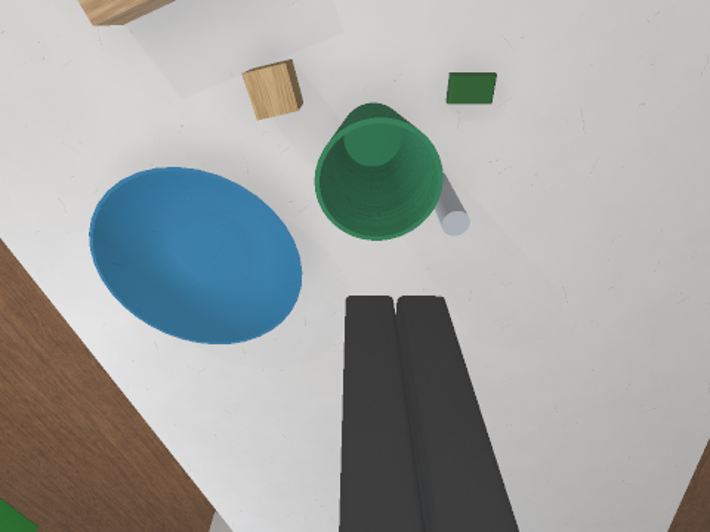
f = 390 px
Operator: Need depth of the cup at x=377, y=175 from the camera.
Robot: About 317 millimetres
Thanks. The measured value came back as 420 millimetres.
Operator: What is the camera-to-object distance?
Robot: 420 millimetres
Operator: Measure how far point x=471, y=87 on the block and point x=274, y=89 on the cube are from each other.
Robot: About 190 millimetres
